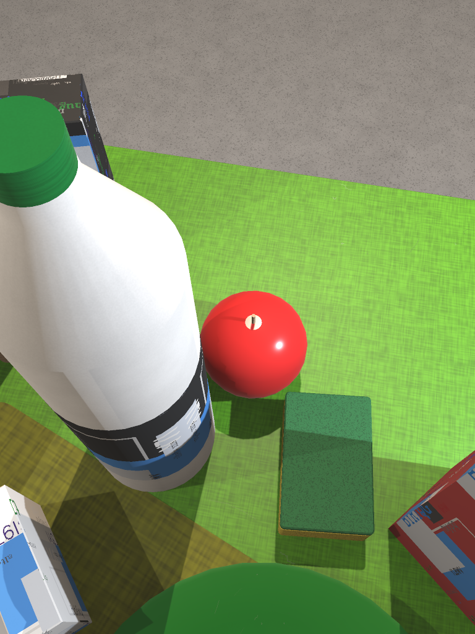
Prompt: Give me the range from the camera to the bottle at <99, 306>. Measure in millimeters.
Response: 218

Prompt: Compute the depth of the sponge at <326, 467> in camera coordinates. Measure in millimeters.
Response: 410

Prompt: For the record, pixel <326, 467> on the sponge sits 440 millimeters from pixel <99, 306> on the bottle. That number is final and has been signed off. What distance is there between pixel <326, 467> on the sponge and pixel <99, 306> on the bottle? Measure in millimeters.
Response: 440

